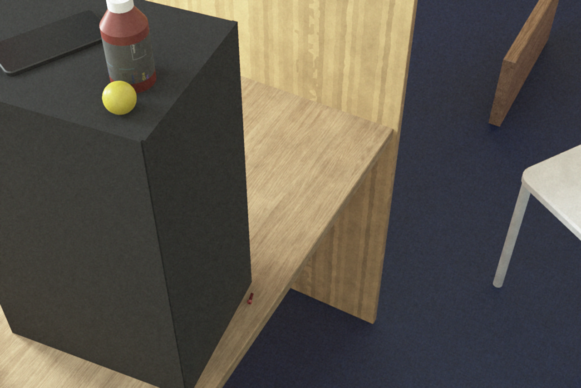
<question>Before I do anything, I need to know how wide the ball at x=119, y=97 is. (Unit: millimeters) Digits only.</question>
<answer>39</answer>
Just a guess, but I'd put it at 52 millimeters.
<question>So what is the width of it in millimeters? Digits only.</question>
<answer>39</answer>
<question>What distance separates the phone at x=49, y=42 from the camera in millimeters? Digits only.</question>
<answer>1063</answer>
